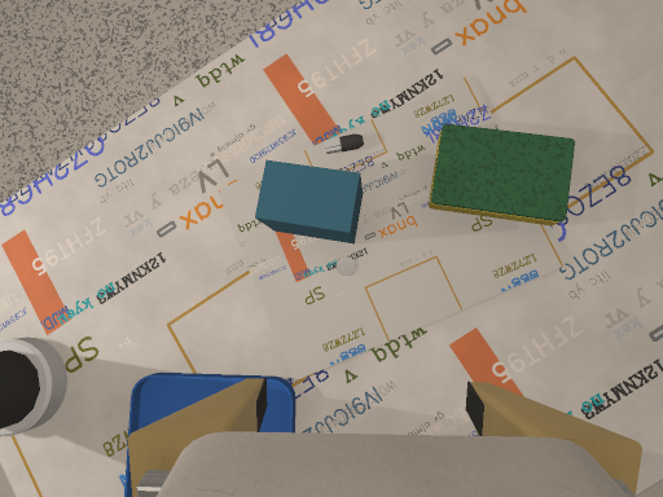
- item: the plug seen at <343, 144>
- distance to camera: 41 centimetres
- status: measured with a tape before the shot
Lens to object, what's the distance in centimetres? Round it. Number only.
41
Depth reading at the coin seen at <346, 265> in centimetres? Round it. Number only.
41
